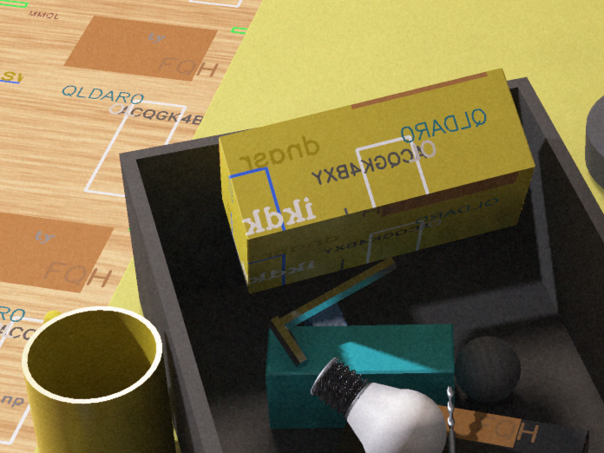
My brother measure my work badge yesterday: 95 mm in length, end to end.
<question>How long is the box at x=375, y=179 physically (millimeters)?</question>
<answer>Probably 178 mm.</answer>
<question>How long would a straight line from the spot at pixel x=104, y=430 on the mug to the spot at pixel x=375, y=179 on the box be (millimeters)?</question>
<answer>Close to 203 mm.</answer>
